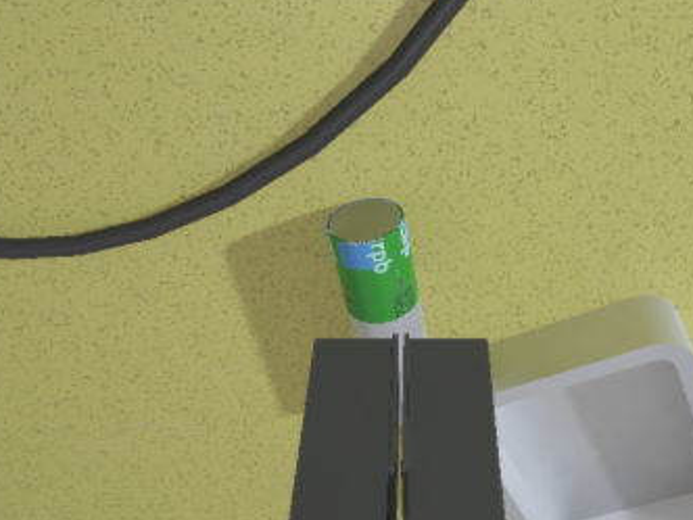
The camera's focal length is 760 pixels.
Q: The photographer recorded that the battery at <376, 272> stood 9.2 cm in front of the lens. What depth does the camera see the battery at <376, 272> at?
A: 9.2 cm
